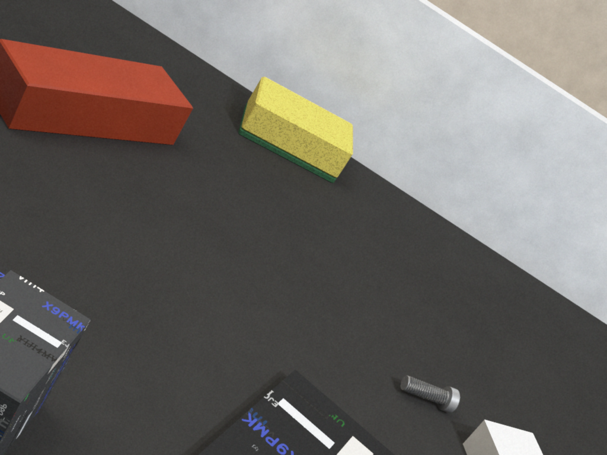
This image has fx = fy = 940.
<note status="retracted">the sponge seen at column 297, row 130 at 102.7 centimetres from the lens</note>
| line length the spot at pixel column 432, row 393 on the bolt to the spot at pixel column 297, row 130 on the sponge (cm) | 30.5 |
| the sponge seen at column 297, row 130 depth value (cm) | 88.1 |
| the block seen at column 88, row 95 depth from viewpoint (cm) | 71.4 |
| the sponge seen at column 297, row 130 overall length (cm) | 11.1 |
